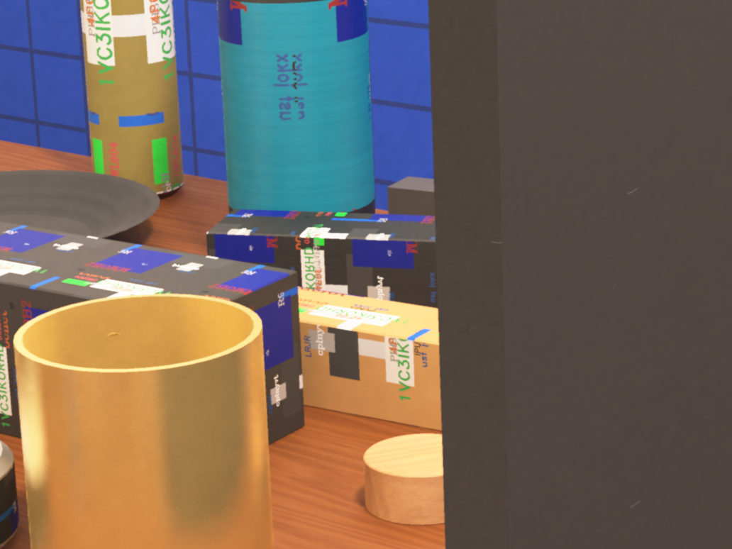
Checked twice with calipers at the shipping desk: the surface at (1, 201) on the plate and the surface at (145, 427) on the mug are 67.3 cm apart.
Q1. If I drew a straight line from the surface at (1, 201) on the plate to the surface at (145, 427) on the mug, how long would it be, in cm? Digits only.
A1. 67.3

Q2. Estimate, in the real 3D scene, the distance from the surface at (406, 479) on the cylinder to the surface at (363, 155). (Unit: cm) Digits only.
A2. 39.2

